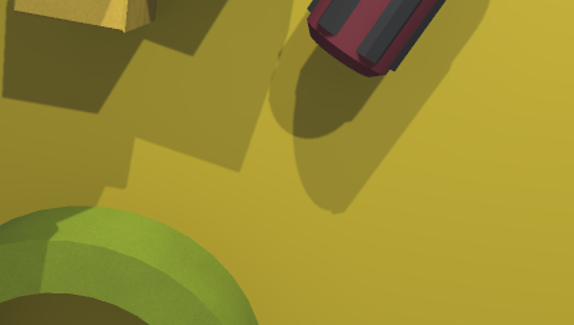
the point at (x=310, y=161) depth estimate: 19.9 cm
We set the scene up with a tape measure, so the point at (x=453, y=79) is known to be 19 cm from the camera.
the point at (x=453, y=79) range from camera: 19 cm
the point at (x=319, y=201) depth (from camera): 20.6 cm
